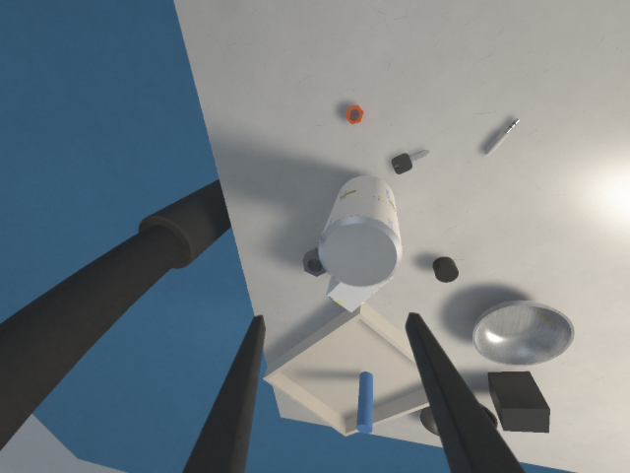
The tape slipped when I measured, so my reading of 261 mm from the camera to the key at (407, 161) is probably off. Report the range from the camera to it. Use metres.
The key at (407, 161) sits about 0.276 m away.
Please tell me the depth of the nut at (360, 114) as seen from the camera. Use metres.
Its depth is about 0.26 m.
